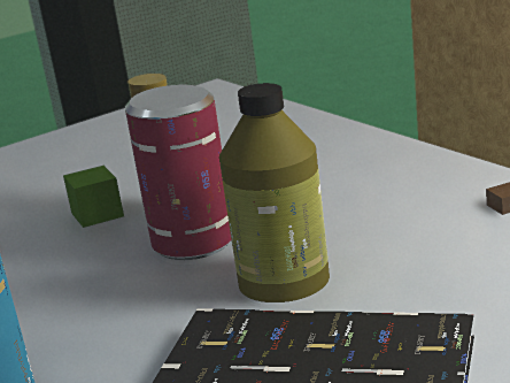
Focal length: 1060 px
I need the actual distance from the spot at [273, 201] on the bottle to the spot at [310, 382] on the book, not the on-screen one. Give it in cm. around 14.5 centimeters
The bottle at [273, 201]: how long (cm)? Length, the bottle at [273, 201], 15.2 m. Roughly 15.2 centimeters. The 15.2 m figure must have the wrong number or unit.
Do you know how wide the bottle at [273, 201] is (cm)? around 6.5 centimeters
